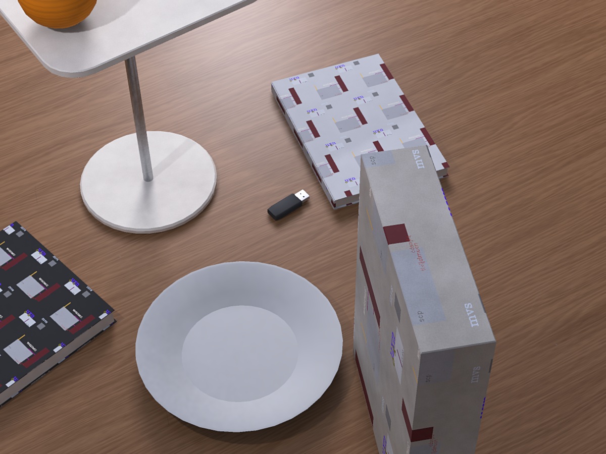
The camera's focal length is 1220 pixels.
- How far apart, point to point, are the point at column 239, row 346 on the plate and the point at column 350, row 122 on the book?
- 31.9 cm.
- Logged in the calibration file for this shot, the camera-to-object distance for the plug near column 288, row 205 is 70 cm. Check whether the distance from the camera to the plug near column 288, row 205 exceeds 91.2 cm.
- No.
